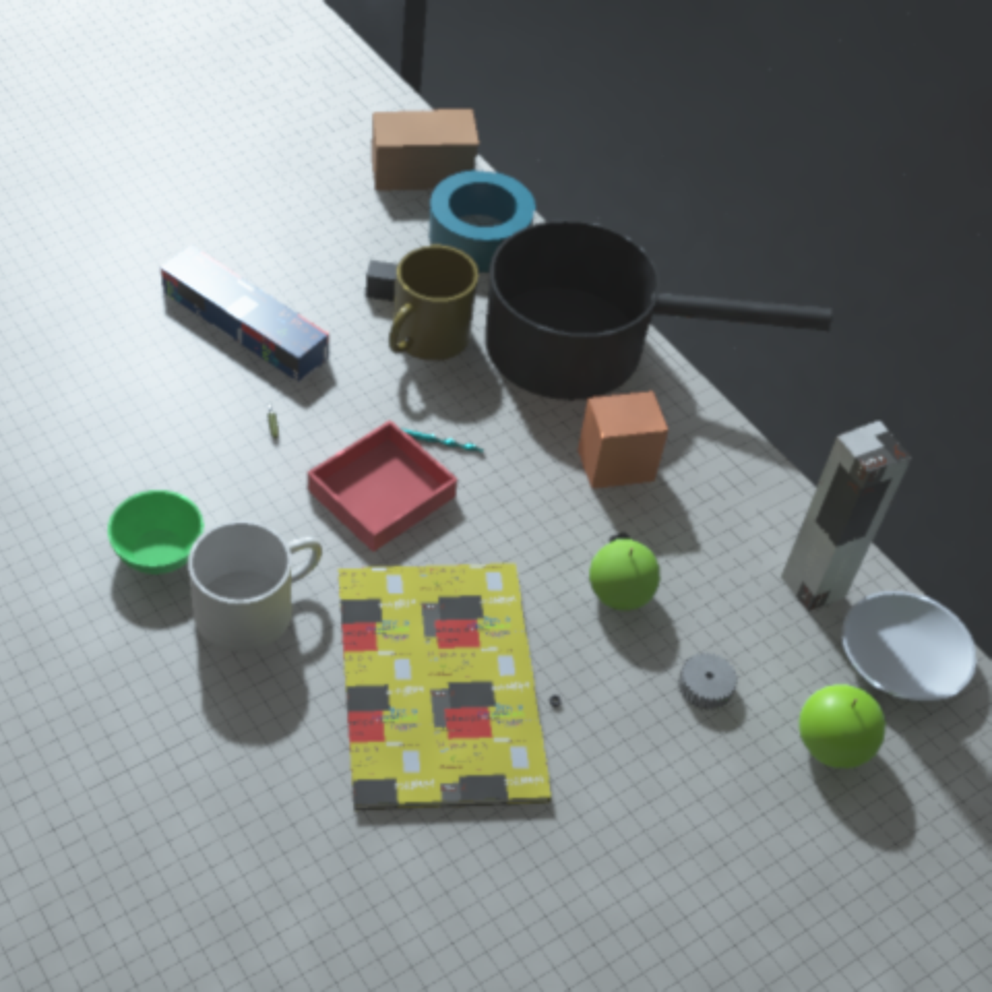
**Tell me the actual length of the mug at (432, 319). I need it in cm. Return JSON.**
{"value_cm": 12}

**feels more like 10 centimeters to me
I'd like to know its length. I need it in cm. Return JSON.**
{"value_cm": 12}

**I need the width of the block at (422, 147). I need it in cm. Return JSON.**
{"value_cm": 12}

